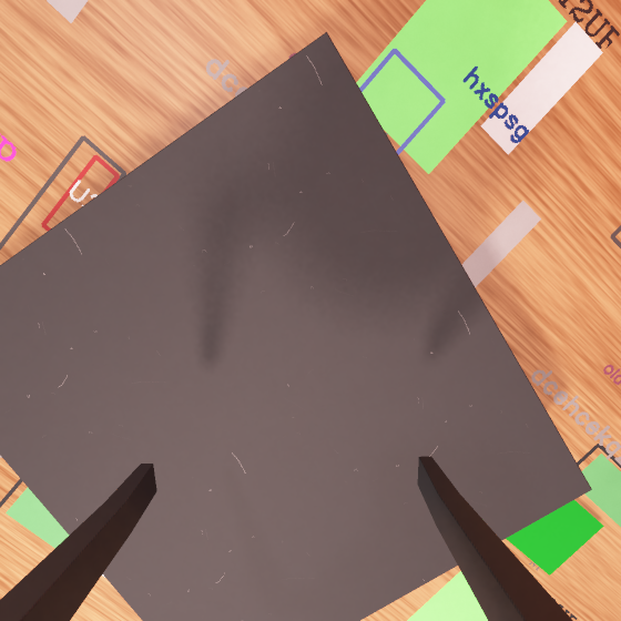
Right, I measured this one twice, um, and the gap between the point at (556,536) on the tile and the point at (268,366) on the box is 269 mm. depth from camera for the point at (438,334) 170 mm
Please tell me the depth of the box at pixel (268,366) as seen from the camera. 172 mm
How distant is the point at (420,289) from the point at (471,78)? 154 mm
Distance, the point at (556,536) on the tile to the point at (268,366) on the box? 269 mm
